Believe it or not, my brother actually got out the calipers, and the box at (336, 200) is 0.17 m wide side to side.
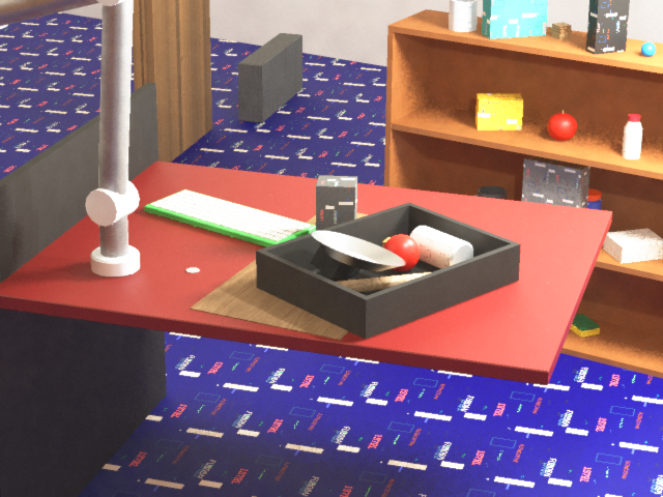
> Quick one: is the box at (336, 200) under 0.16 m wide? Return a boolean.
False
